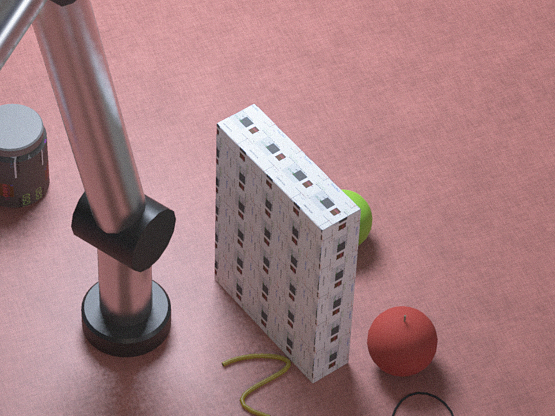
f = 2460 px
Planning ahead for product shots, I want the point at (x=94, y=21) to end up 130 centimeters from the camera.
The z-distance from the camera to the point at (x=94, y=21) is 251 centimeters.
